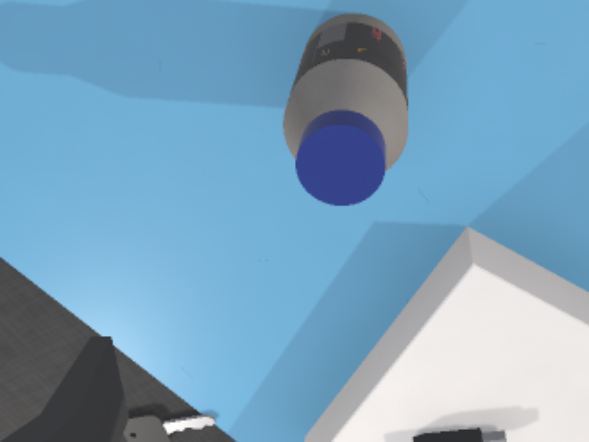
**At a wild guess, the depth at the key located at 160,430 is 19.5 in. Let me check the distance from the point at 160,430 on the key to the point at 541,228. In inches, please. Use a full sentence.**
The Euclidean distance from the point at 160,430 on the key to the point at 541,228 measures 9.9 in.

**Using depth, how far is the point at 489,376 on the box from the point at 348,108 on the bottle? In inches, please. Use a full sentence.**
In the real scene, the point at 489,376 on the box and the point at 348,108 on the bottle are separated by 7.3 in, point to point.

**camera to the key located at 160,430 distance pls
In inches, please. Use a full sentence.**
The range from the camera to the key located at 160,430 is 18.6 in.

